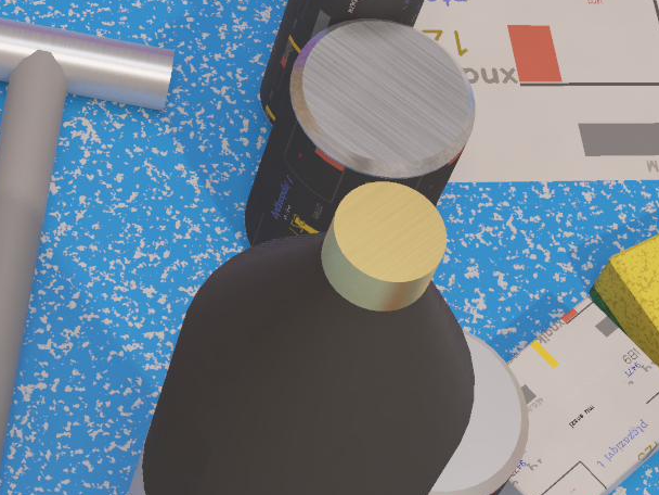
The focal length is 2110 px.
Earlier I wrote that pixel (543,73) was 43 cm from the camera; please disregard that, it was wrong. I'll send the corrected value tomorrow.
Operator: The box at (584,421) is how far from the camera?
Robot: 86.1 cm
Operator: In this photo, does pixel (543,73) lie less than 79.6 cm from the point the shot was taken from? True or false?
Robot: false
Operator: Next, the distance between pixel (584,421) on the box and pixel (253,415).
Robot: 30.6 cm
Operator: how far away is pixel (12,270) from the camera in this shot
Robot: 84.2 cm
